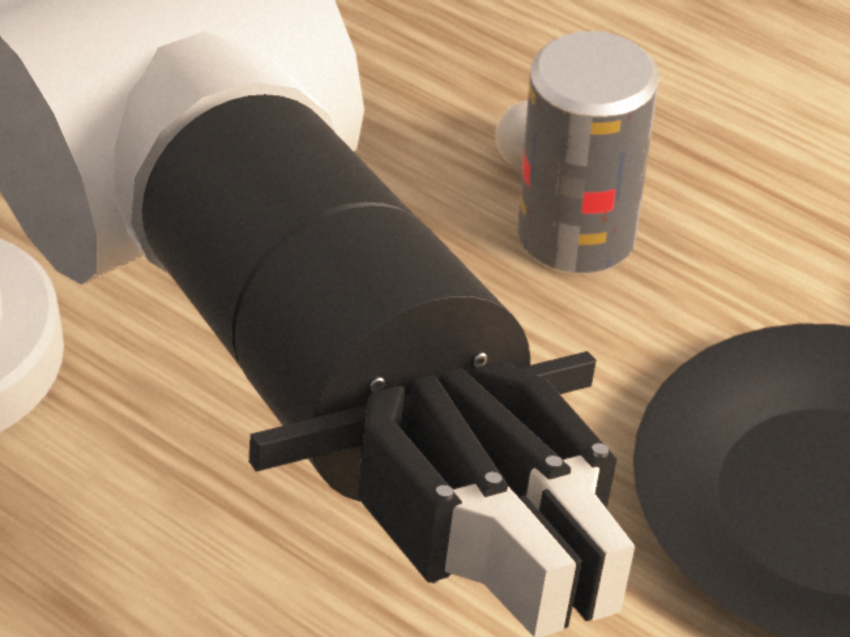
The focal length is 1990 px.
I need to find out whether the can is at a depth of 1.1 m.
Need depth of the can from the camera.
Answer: 1.022 m
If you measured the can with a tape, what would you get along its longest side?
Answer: 0.132 m
